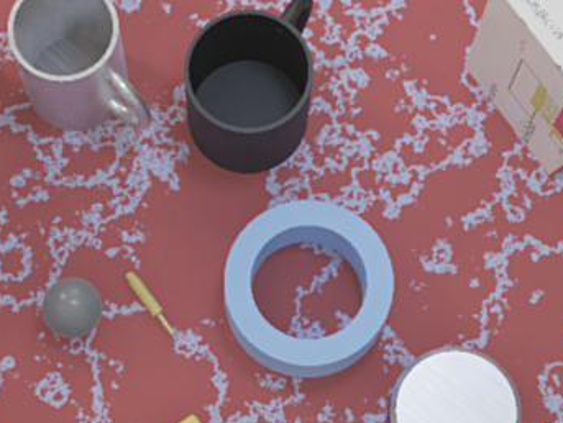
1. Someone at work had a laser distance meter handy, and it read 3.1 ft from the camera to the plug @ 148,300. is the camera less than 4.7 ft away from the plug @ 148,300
Yes
